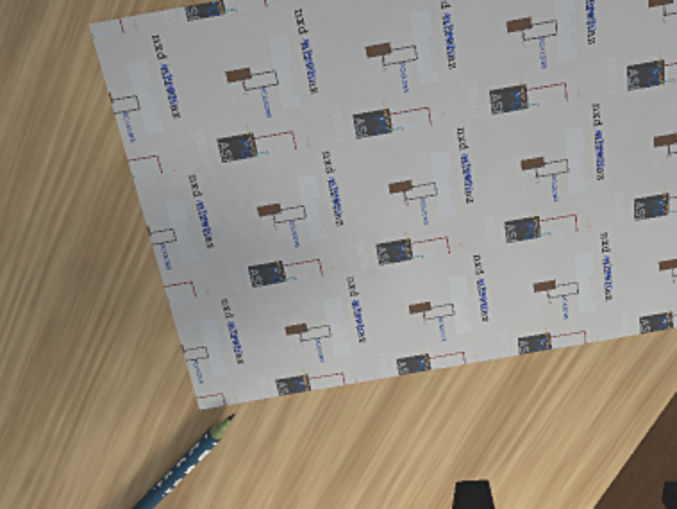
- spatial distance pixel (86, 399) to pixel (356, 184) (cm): 19.3
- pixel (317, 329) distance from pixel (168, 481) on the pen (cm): 12.5
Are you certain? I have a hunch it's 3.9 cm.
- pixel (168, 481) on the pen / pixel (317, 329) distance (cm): 12.5
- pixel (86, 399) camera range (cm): 44.3
